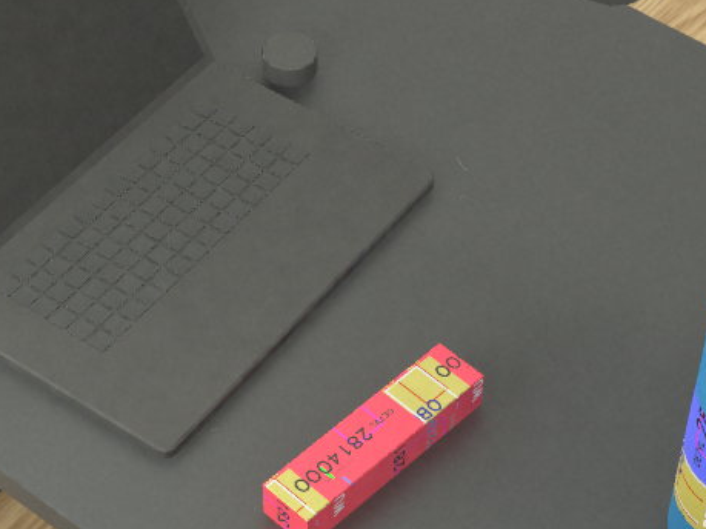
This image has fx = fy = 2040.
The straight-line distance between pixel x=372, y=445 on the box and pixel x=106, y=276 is 0.28 metres.
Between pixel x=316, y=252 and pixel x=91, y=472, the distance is 0.26 metres.
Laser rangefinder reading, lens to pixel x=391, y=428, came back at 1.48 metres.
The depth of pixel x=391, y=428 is 1.48 metres.
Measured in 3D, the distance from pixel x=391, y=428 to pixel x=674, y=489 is 0.21 metres.
